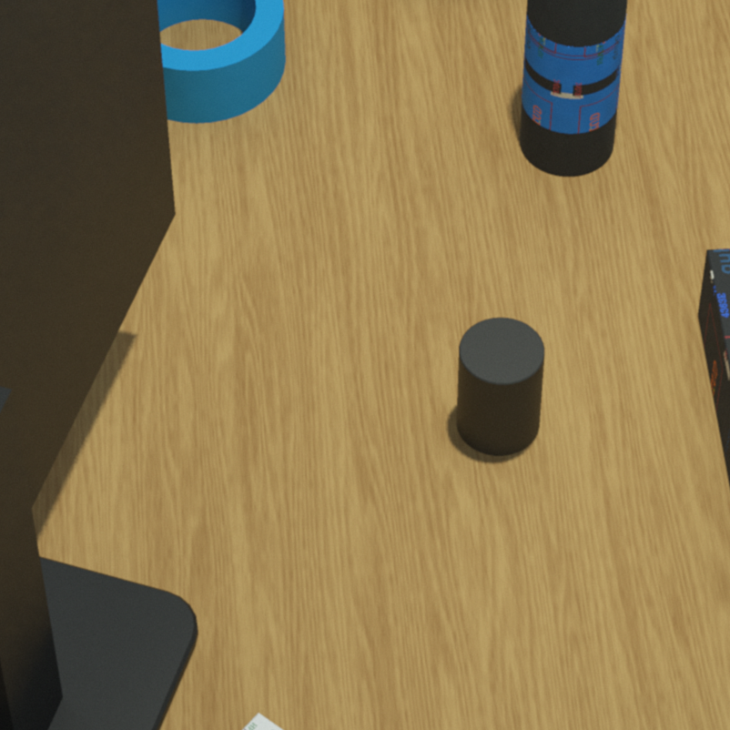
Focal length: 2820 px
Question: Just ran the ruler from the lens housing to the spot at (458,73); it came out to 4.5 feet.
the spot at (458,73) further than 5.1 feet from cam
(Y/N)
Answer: N

